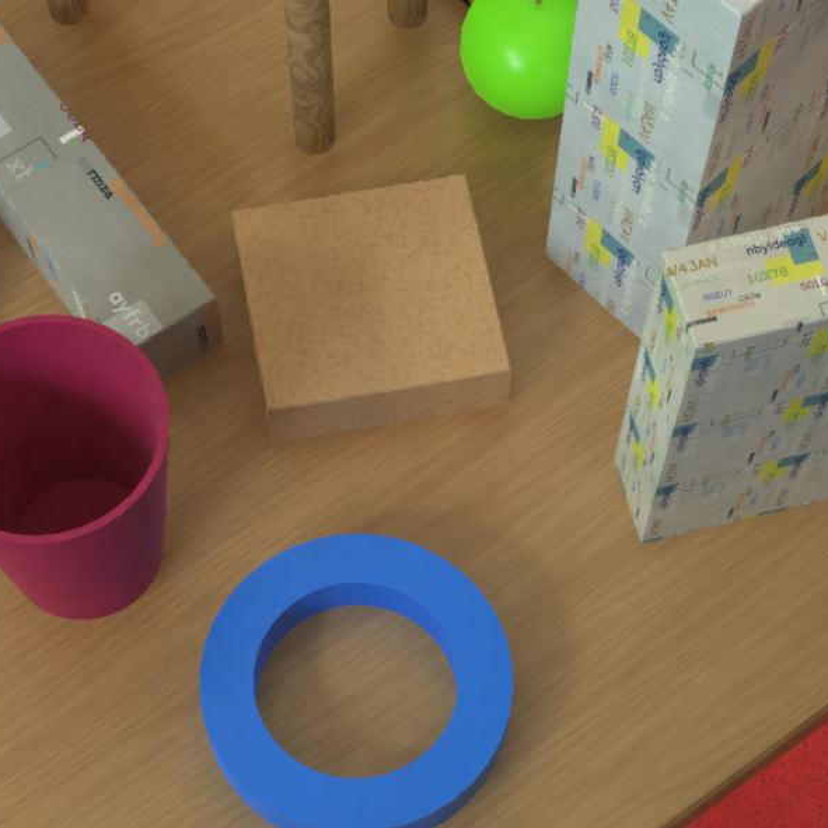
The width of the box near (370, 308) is 96 mm.
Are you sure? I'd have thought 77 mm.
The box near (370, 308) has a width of 96 mm.
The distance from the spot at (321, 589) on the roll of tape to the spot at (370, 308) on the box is 117 mm.
